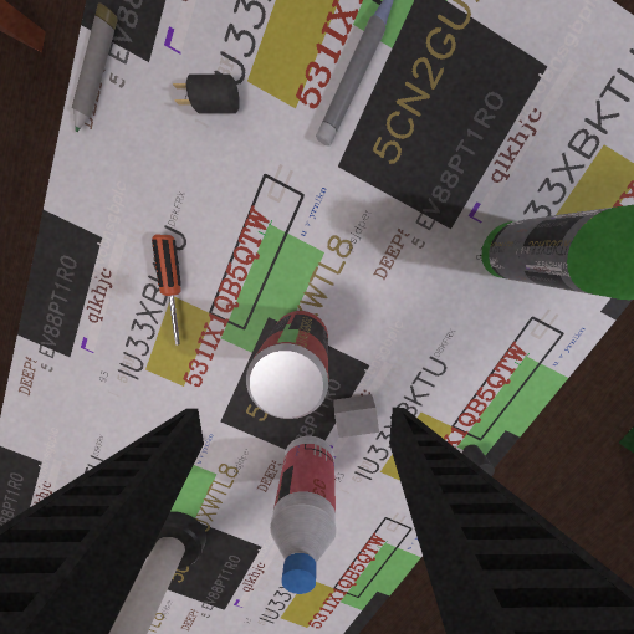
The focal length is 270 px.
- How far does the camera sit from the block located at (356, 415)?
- 32.2 centimeters.
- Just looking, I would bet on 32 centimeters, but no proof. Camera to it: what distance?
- 32.2 centimeters.
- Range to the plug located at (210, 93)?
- 25 centimeters.
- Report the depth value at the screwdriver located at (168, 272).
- 29.8 centimeters.
